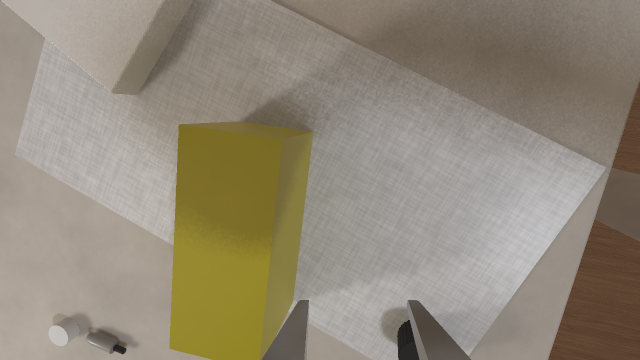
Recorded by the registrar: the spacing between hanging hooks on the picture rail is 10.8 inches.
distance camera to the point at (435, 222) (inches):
10
